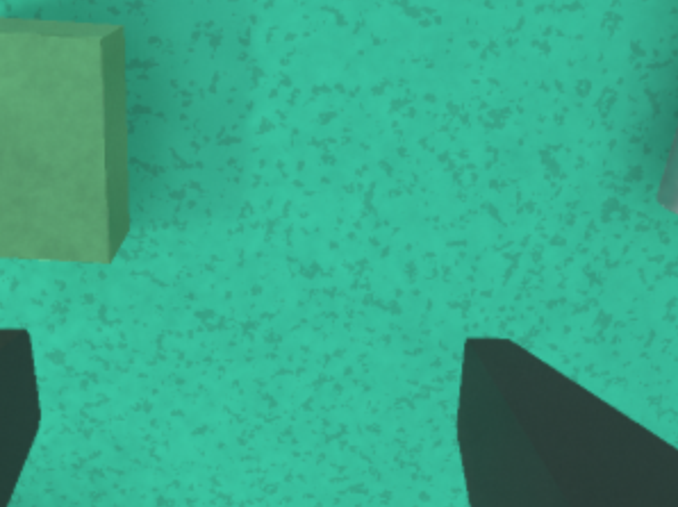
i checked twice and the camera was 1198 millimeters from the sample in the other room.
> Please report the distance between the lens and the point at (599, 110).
167 millimeters.
